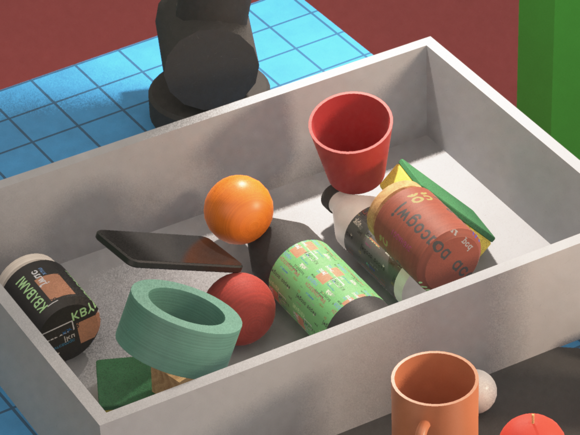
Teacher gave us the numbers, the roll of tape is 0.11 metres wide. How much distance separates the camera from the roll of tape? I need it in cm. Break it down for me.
True size = 11.0 cm (your figure)
Edges: (123, 310), (233, 348)
Apparent size = √((233 - 123)² + (348 - 310)²) = 116 px
Focal length ≈ 2660 px
Distance = focal length · true size / apparent size = 2660 · 11.0 / 116 = 252.2 cm
